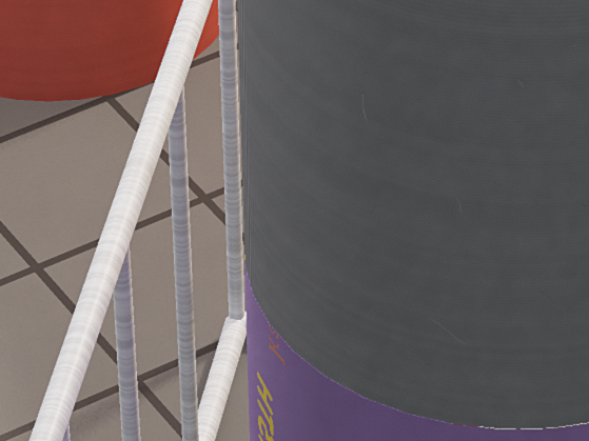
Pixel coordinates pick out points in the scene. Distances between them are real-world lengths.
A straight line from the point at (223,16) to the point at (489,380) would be 0.209m long.
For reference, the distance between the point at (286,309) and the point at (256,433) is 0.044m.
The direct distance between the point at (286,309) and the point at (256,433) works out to 0.044m.
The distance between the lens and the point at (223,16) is 0.831m.
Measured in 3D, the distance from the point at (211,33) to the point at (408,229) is 0.38m.
